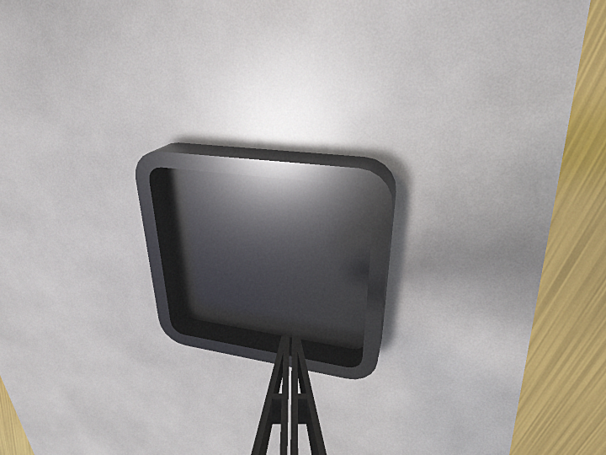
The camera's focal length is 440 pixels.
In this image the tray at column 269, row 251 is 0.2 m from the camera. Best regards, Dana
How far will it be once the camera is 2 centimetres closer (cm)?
18 centimetres

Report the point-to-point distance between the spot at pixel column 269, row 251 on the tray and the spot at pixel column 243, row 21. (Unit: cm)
approx. 9.6 centimetres

